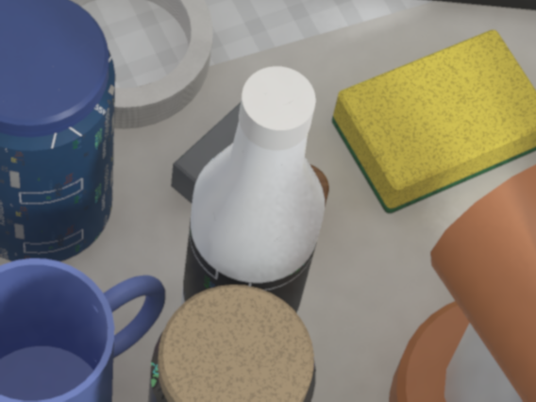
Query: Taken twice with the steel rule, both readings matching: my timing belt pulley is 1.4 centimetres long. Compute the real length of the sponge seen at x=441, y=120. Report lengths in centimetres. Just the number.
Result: 10.7
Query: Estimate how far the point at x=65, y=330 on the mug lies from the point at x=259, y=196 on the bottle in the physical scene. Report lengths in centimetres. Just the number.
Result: 16.7
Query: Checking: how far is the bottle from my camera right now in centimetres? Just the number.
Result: 73.1
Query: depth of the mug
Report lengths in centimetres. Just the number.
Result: 84.6
